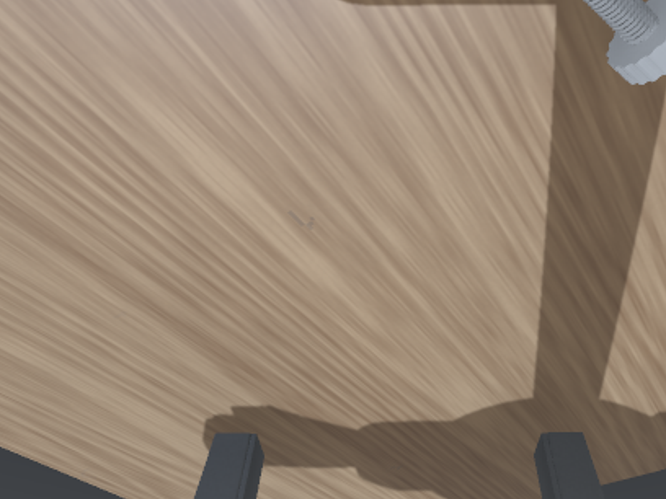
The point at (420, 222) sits 8.5 cm from the camera.
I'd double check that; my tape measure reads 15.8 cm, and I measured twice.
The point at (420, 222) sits 15.8 cm from the camera.
